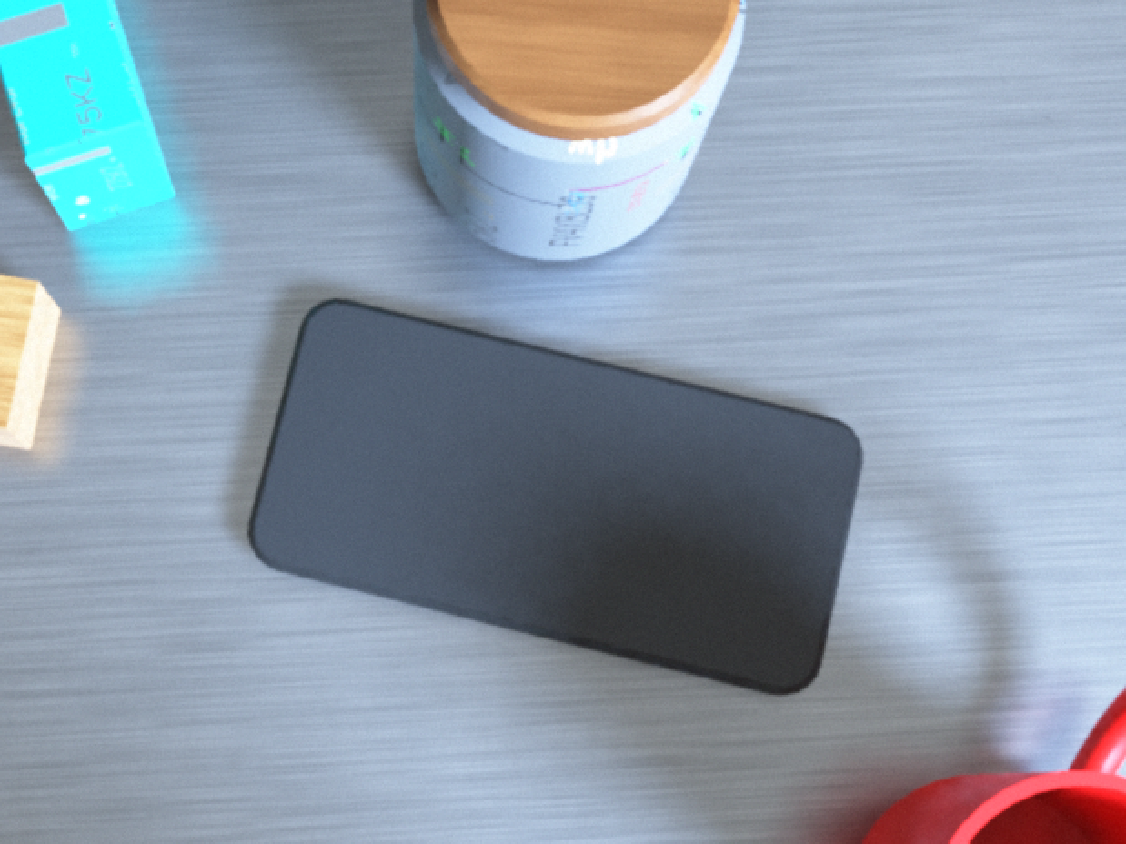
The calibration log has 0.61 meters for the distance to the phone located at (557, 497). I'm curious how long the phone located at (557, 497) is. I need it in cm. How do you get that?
Depth = 61.0 cm (given)
Endpoints: (275, 424), (841, 566)
Size in the image = √((841 - 275)² + (566 - 424)²) = 584 px
Focal length ≈ 2450 px
Actual size = depth · size in the image / focal length = 61.0 · 584 / 2450 = 14.5 cm
